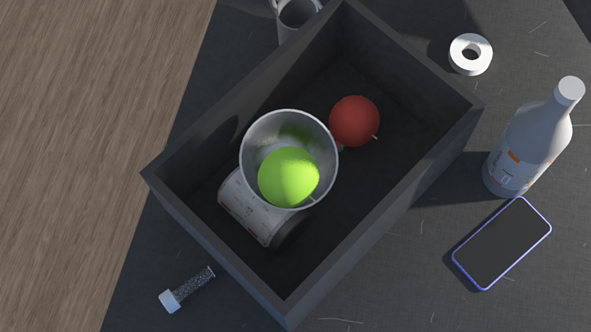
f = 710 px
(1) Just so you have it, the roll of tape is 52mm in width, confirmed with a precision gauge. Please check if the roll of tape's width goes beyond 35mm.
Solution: yes
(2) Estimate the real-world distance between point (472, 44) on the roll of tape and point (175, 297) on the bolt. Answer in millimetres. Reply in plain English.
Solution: 474mm
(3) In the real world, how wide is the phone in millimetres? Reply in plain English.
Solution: 55mm
